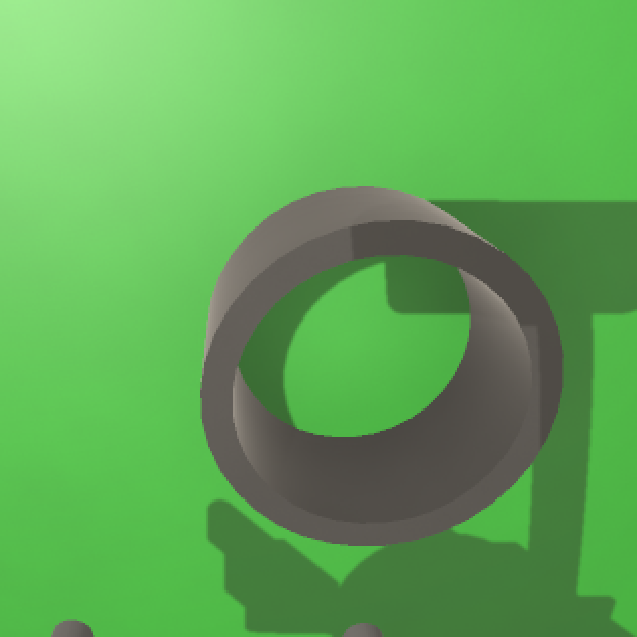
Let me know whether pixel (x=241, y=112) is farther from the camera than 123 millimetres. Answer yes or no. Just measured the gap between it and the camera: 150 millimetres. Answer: yes
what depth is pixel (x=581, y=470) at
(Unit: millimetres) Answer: 193 millimetres
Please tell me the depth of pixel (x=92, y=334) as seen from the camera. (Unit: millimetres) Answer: 163 millimetres
